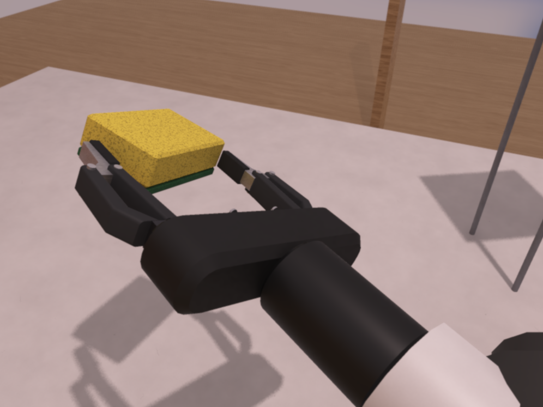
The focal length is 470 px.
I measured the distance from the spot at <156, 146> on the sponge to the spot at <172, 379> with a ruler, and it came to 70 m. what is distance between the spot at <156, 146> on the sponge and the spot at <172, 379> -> Roughly 0.267 m. The 70 m figure must have the wrong number or unit.
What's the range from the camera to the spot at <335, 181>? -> 0.735 m.
